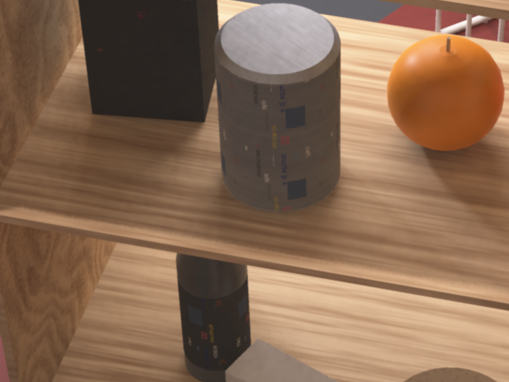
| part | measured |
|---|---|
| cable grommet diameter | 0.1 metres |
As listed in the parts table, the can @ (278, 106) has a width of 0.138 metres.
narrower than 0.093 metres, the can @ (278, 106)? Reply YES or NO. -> NO
